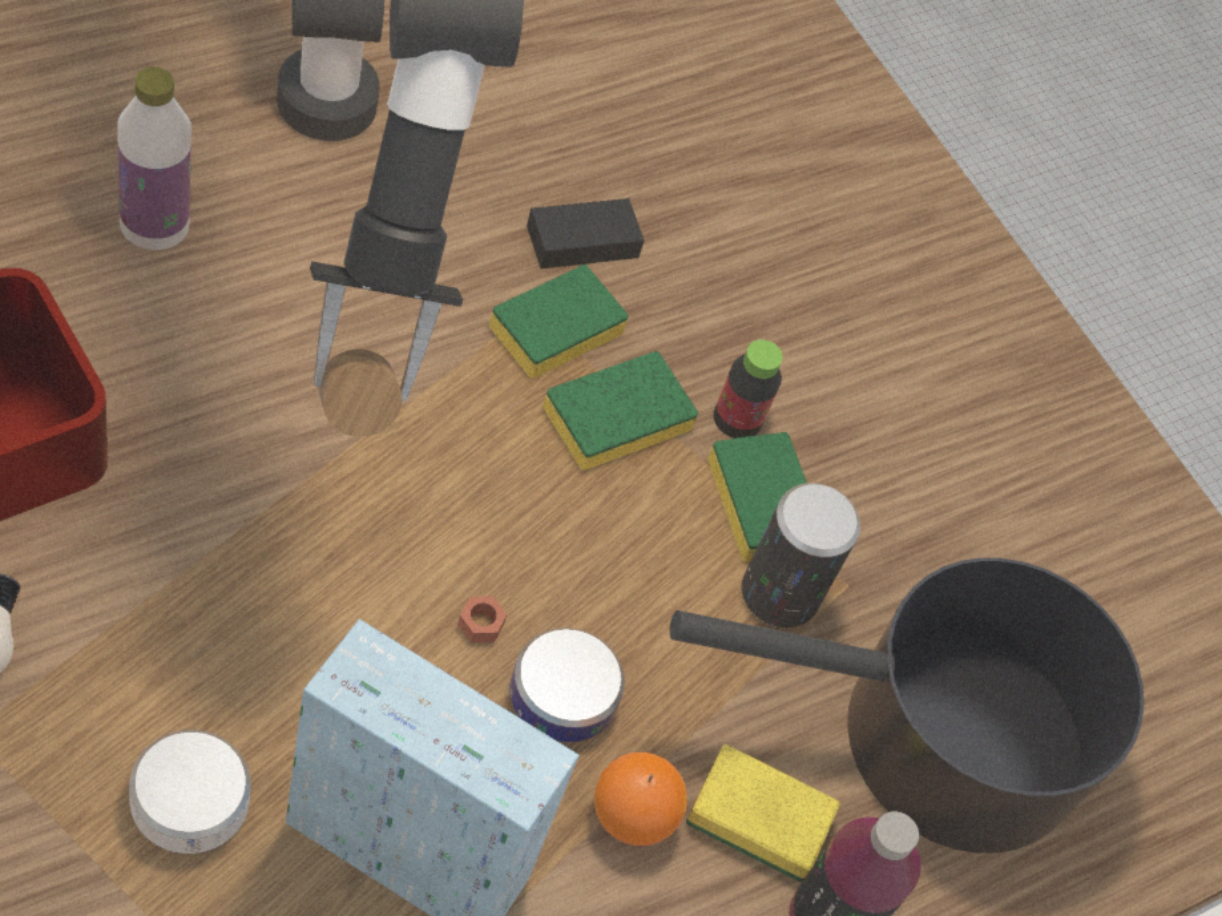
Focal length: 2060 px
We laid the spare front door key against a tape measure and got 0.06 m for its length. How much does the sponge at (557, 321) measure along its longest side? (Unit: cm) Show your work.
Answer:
Depth ≈ 175.0 cm
Edges: (505, 346), (611, 293)
Size in the image = sqrt((611 - 505)^2 + (346 - 293)^2) = 119 px
Actual size = depth * size in the image / focal length = 175.0 * 119 / 2060 = 10.1 cm
